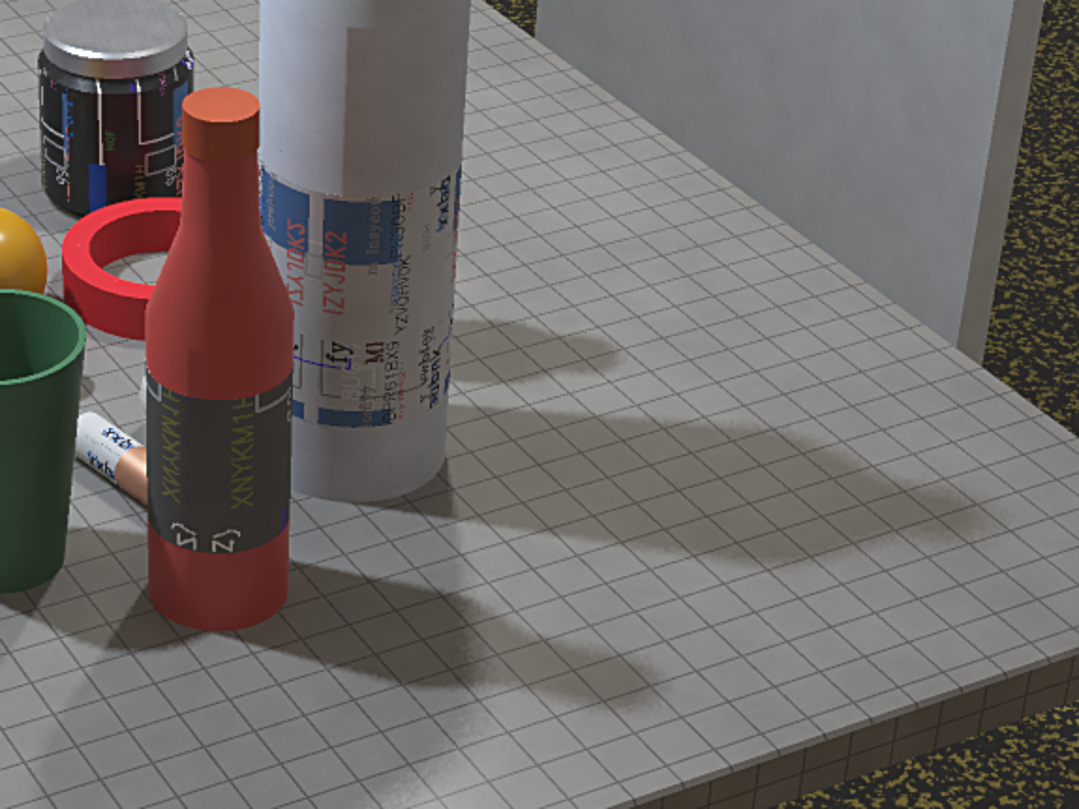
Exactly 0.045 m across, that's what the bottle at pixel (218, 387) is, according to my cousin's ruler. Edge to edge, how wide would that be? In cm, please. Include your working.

Real size: about 4.5 cm, as given
No estimate is needed, so the answer is 4.5 cm.
